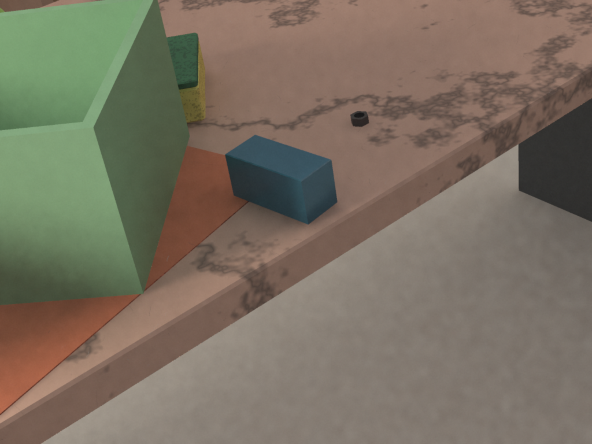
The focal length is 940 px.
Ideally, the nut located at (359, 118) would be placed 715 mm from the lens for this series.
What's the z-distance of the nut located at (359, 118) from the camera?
The nut located at (359, 118) sits about 725 mm away.
